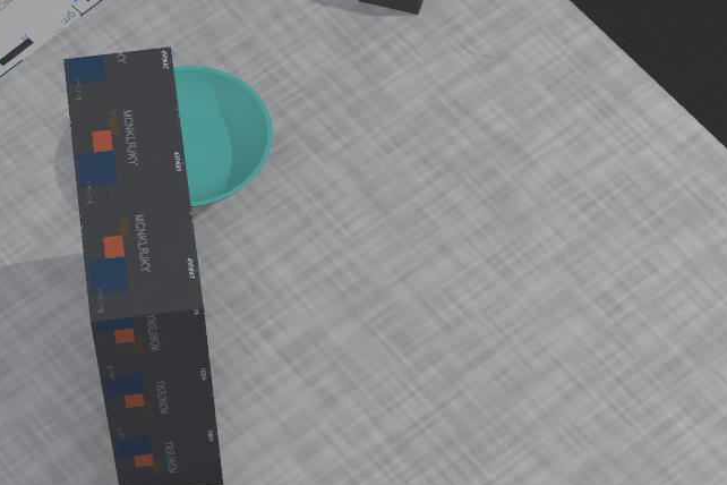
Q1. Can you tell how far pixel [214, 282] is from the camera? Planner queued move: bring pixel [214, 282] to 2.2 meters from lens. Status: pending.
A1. About 1.74 meters.

